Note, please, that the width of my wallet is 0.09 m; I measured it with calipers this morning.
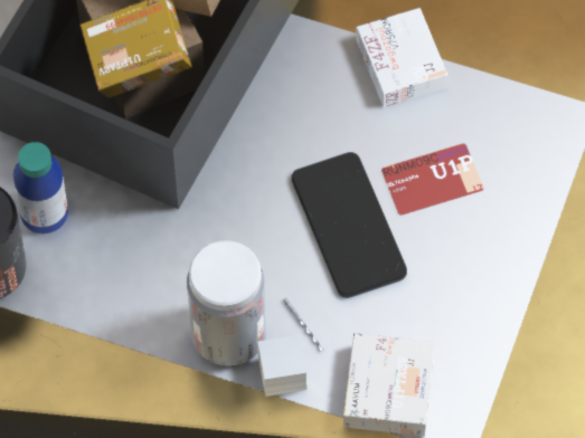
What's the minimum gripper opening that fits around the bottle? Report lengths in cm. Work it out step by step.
Distance from the camera ≈ 305.3 cm
Endpoints: (15, 191), (63, 184)
Size in pixels = √((63 - 15)² + (191 - 184)²) = 49 px
Focal length ≈ 3290 px
Real size = distance from the camera × size in pixels / focal length = 305.3 × 49 / 3290 = 4.5 cm
